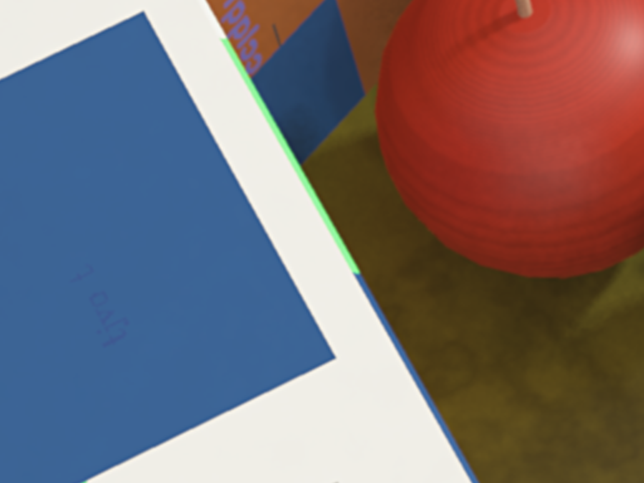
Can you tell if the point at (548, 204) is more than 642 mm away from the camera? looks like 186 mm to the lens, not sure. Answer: Yep
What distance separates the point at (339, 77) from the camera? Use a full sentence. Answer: In camera coordinates, the point at (339, 77) has a depth of 857 mm.
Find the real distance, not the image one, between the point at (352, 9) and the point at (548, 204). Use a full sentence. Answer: A straight line from the point at (352, 9) to the point at (548, 204) would be 73 mm long.
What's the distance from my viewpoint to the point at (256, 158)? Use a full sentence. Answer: Seen from the camera, the point at (256, 158) lies at a depth of 502 mm.
